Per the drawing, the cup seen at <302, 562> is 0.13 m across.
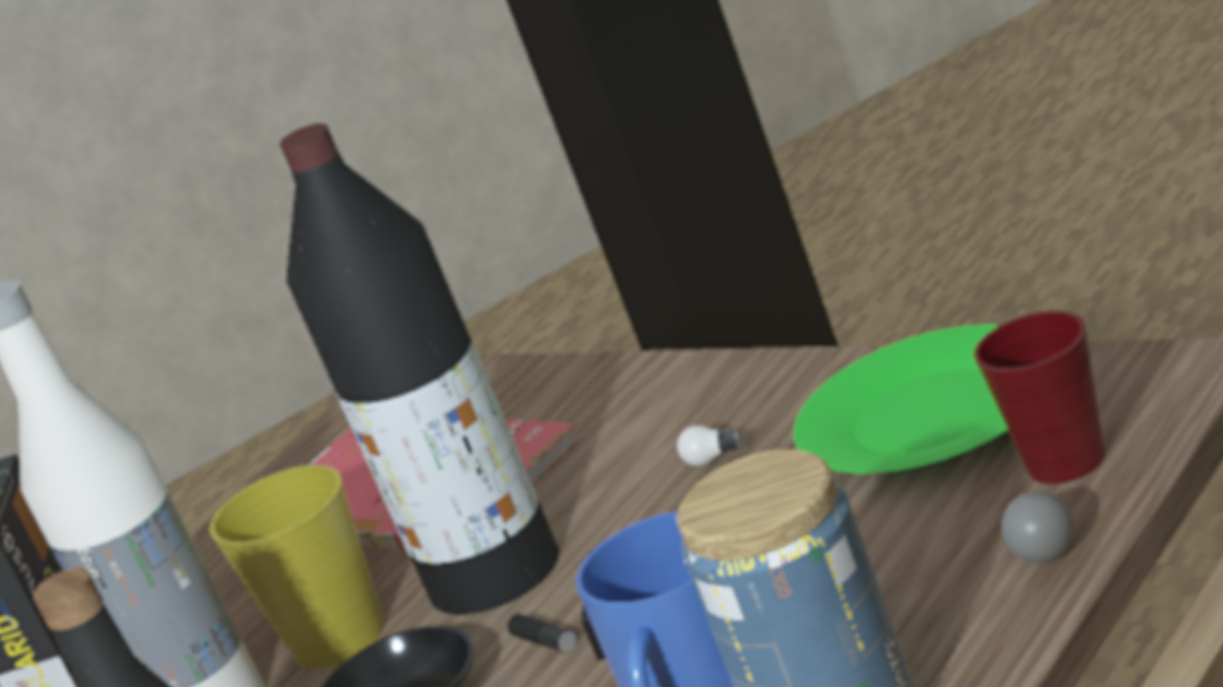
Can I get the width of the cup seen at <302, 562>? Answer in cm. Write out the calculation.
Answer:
Actual size = 13.0 cm (given)
Answer: 13.0 cm
